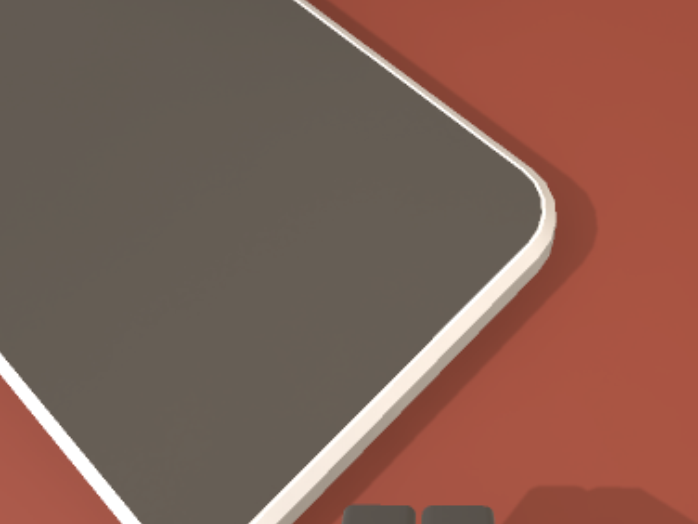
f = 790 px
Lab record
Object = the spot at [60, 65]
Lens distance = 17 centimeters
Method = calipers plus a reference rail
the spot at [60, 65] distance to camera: 17 centimeters.
